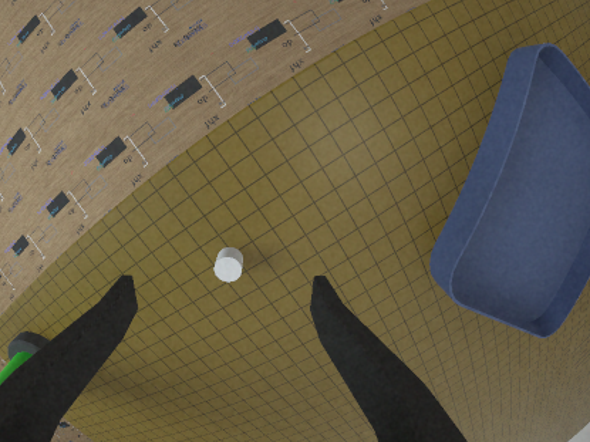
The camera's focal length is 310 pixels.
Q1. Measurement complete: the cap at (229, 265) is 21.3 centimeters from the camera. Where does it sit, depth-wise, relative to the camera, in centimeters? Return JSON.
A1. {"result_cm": 21.3}

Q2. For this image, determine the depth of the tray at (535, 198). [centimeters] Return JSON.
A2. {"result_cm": 24.2}

